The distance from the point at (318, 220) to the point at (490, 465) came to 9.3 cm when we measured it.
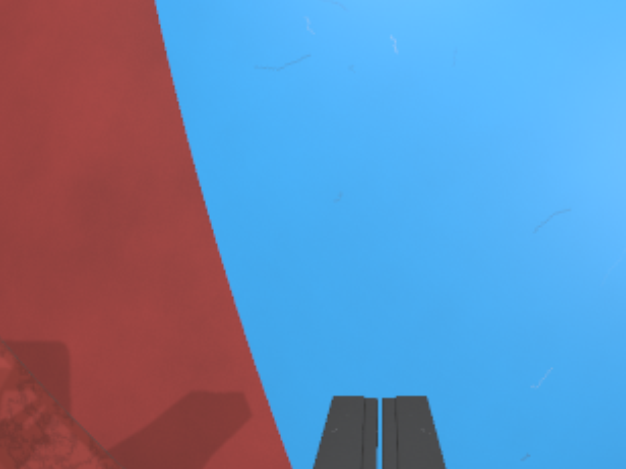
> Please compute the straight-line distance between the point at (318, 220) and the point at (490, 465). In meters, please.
0.093m.
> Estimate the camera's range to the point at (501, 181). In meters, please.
Around 0.149m.
